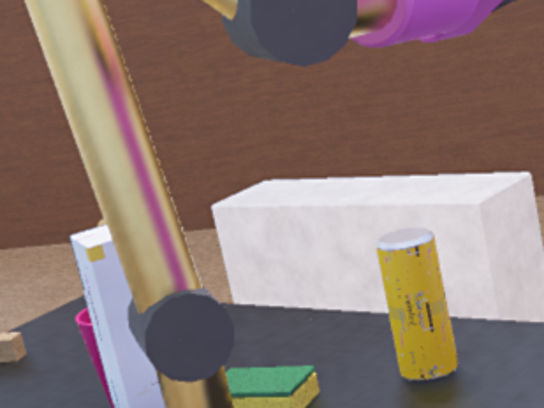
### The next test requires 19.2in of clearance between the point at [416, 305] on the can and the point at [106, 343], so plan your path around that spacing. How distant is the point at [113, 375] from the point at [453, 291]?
About 56.6in

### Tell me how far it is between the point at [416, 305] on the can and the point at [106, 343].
About 10.9in

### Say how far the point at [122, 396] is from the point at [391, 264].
About 10.5in

